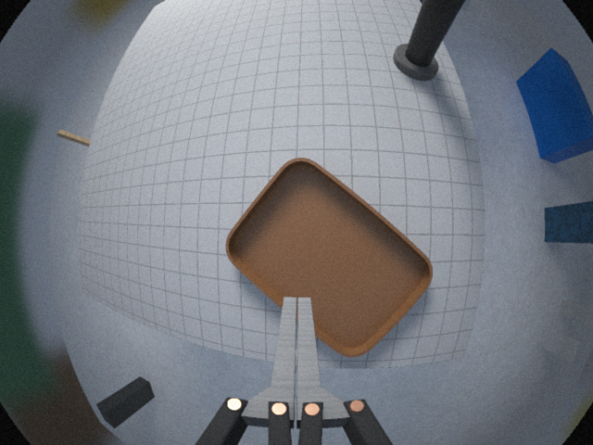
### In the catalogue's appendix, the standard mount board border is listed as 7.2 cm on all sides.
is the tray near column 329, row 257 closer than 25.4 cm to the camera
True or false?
False.

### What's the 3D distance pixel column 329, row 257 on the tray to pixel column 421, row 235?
In the real scene, pixel column 329, row 257 on the tray and pixel column 421, row 235 are separated by 14.3 cm, point to point.

